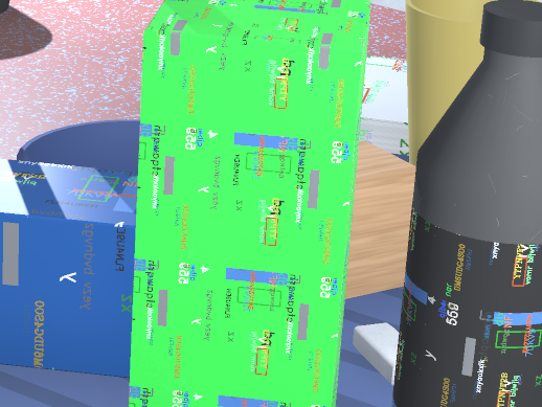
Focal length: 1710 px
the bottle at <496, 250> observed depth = 0.61 metres.
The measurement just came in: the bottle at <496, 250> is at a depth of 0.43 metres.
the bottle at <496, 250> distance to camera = 0.43 metres.
